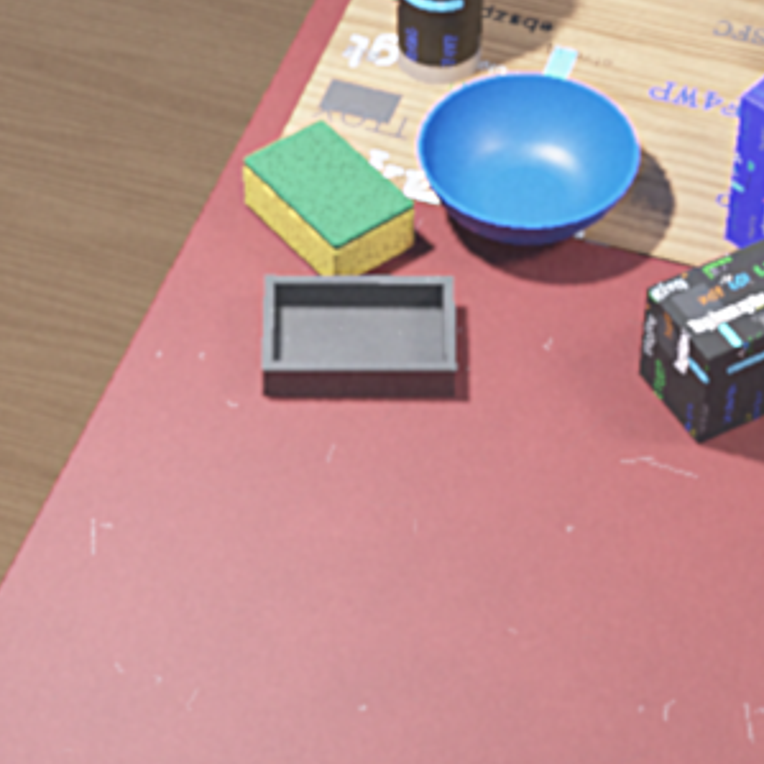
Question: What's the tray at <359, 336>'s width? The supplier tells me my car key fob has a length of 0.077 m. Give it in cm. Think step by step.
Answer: Depth ≈ 201.2 cm
Edge pixels: (264, 337), (453, 337)
Size in pixels = 453 − 264 = 189 px
Focal length ≈ 3360 px
Physical size = depth × size in pixels ÷ focal length = 201.2 × 189 ÷ 3360 = 11.3 cm
